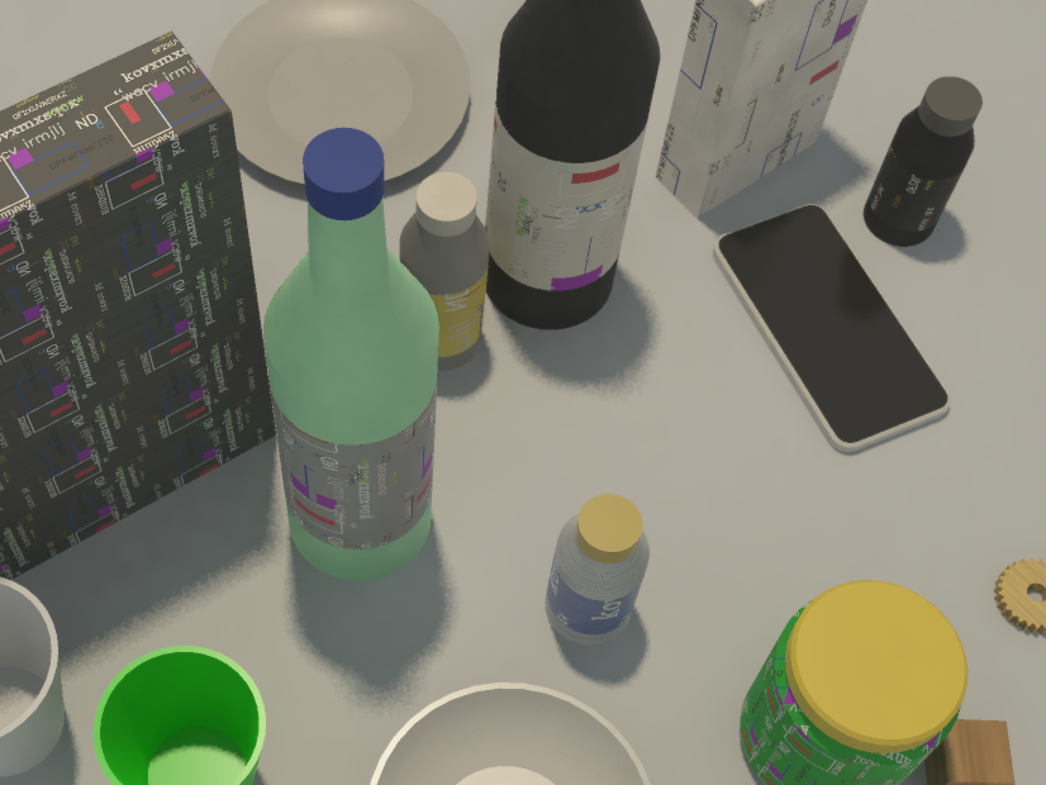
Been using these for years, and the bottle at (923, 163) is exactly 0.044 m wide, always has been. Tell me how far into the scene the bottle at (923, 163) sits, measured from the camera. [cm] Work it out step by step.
Real span ≈ 4.4 cm (from the question)
Endpoints: (891, 145), (960, 176)
Span in pixels = √((960 − 891)² + (176 − 145)²) = 76 px
Focal length ≈ 1620 px
Depth = focal length × real span ÷ span in pixels = 1620 × 4.4 ÷ 76 = 93.8 cm
